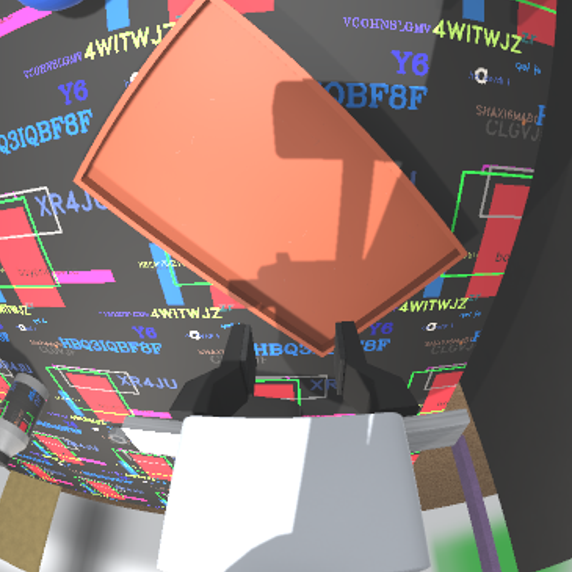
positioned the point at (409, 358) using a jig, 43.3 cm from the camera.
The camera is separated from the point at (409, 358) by 43.3 cm.
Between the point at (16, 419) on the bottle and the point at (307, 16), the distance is 66.5 cm.
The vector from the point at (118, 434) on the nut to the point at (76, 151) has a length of 51.3 cm.
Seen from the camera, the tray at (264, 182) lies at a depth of 28.7 cm.
